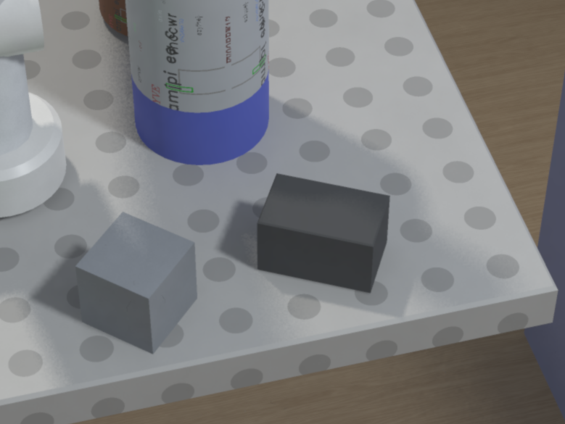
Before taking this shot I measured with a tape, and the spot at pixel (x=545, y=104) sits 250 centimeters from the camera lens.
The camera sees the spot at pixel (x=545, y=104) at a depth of 250 centimeters.
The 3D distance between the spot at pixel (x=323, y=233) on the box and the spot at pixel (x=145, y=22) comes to 15 centimeters.
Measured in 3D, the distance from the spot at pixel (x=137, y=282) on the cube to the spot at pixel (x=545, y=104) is 165 centimeters.
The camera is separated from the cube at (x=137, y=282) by 92 centimeters.
